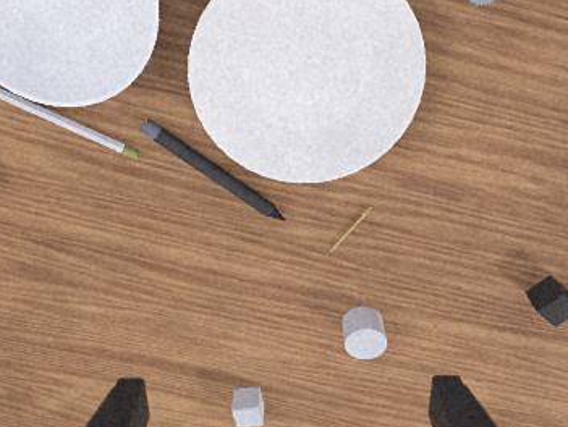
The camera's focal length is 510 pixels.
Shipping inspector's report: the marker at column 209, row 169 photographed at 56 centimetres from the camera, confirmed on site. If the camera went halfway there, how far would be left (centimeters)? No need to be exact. 28 centimetres
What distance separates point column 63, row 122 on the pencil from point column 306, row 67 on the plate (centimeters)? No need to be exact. 27 centimetres
